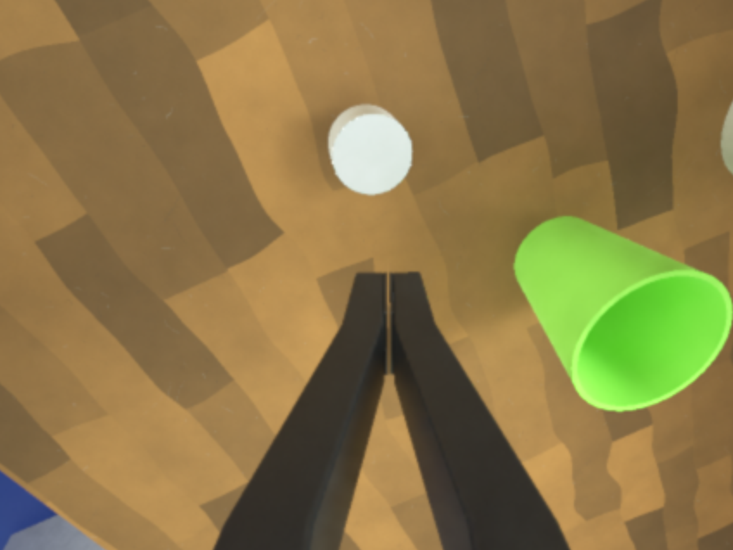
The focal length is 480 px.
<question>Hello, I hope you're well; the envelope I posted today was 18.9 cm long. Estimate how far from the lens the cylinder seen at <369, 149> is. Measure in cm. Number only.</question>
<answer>24.2</answer>
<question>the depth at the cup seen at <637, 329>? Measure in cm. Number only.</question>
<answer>28.9</answer>
